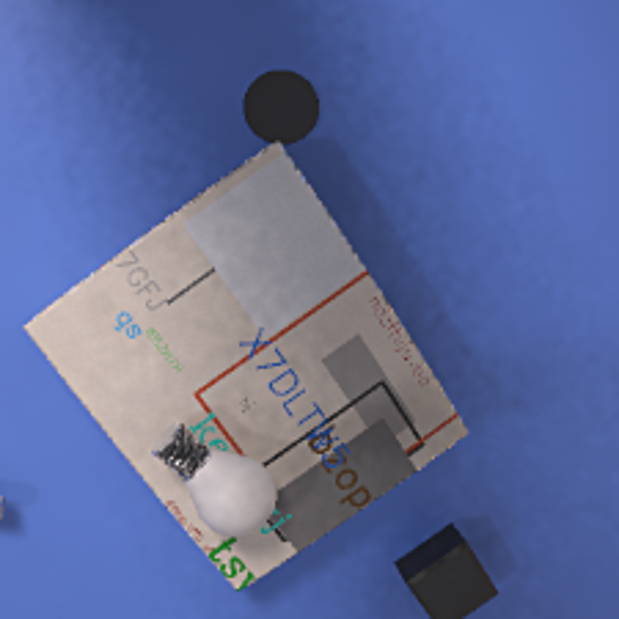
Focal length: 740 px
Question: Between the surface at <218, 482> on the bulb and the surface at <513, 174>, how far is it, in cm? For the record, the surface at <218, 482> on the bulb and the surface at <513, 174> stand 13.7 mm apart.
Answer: About 13.7 centimeters, going by the photo. Is 13.7 mm a typo?

